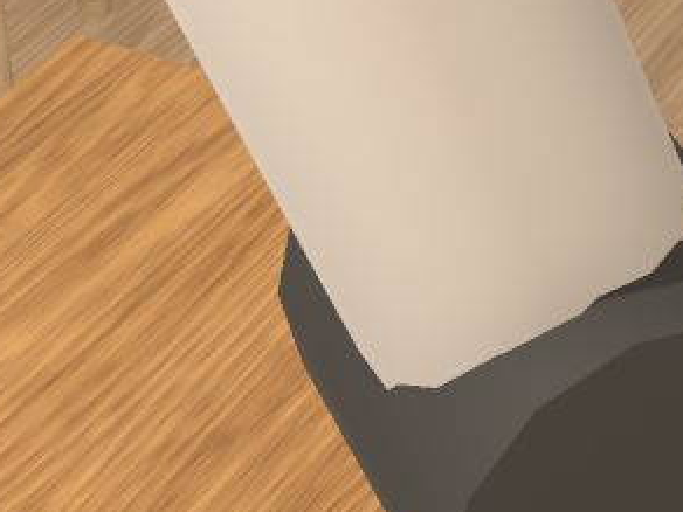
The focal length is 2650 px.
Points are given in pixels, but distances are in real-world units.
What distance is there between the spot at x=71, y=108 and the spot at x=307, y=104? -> A string stretched from the spot at x=71, y=108 to the spot at x=307, y=104 would measure 21.1 inches.
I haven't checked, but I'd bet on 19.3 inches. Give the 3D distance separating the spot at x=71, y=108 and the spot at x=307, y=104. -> Measured in 3D, the distance from the spot at x=71, y=108 to the spot at x=307, y=104 is 21.1 inches.
